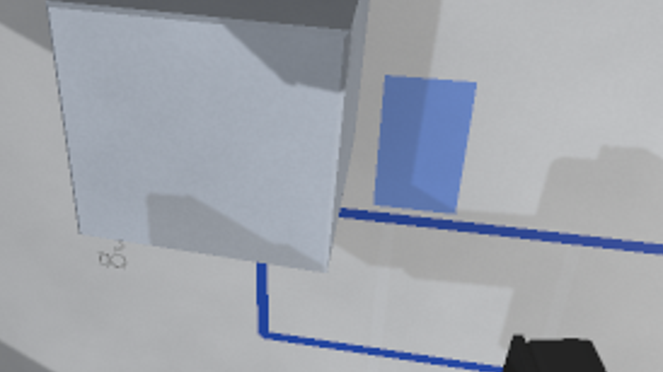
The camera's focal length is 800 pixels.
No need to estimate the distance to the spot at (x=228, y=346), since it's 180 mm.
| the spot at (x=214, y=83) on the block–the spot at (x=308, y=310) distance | 83 mm |
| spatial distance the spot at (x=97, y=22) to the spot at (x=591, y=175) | 88 mm |
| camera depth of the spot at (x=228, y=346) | 180 mm |
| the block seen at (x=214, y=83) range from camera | 97 mm |
